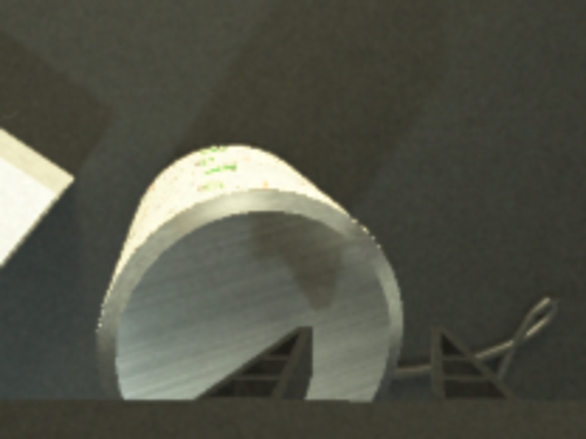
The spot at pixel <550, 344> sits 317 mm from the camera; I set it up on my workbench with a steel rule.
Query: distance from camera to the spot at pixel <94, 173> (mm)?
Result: 280
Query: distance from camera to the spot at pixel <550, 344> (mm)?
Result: 317
